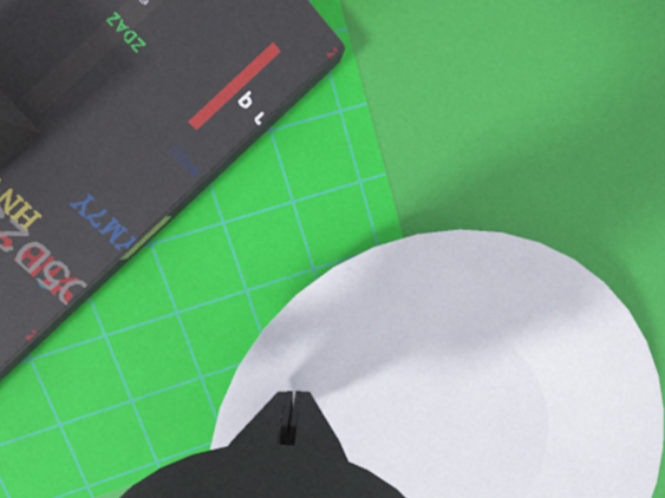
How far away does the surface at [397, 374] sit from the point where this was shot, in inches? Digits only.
6.4
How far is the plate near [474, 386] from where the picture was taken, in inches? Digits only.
6.6
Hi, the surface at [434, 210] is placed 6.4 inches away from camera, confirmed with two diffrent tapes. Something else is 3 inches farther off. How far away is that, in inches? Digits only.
9.4
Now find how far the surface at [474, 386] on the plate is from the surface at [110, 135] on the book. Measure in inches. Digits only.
7.3
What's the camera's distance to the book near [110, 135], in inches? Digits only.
5
